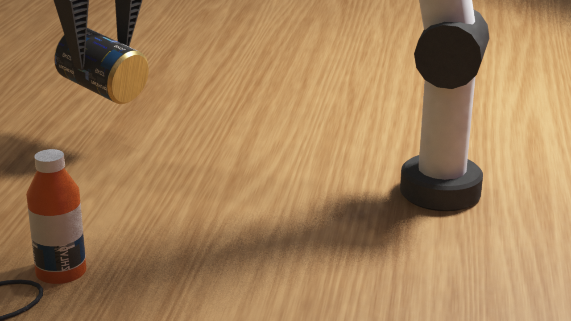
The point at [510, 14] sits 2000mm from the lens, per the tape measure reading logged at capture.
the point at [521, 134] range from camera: 1485mm
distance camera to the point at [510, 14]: 2000mm
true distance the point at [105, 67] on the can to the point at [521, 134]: 606mm
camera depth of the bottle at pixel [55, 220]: 1082mm
